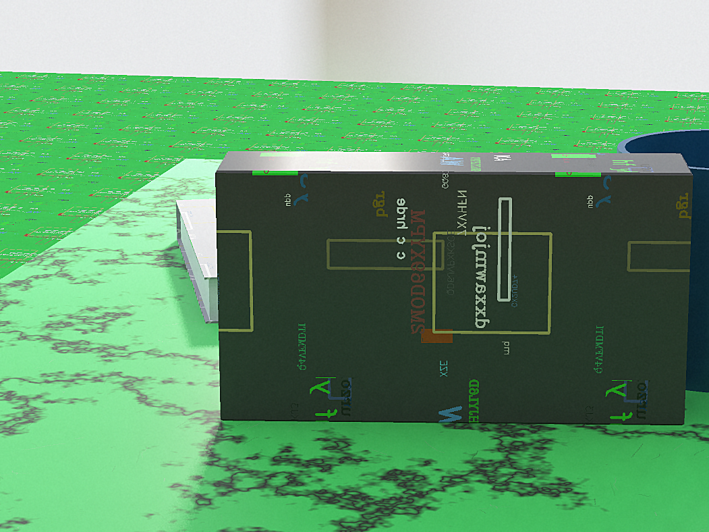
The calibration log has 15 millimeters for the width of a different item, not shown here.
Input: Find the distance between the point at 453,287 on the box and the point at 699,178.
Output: That's roughly 108 millimeters.
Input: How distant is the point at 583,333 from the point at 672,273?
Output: Around 39 millimeters, point to point.
